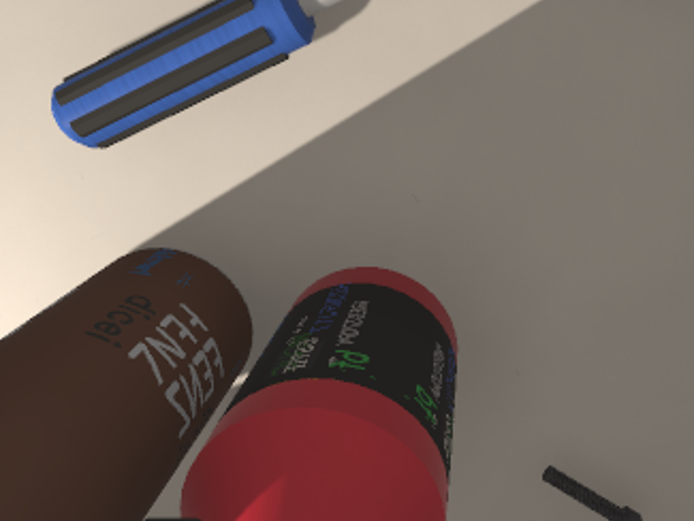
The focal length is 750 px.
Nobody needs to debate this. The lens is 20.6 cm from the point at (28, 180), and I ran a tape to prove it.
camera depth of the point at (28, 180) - 20.6 cm
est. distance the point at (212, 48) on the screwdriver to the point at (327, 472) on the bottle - 9.7 cm
